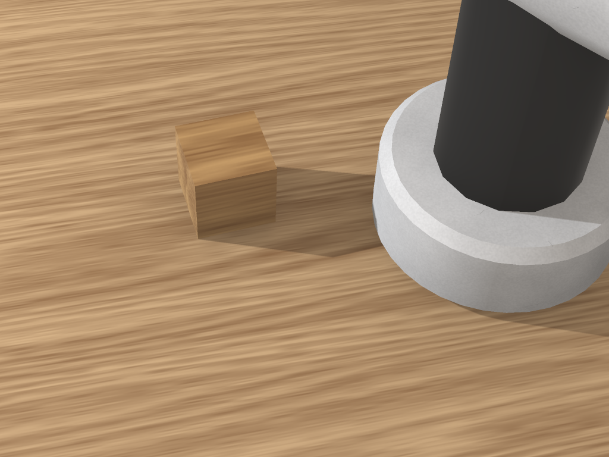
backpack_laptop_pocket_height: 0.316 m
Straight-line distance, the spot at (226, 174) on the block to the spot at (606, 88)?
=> 0.127 m
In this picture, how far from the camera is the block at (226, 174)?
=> 0.379 m
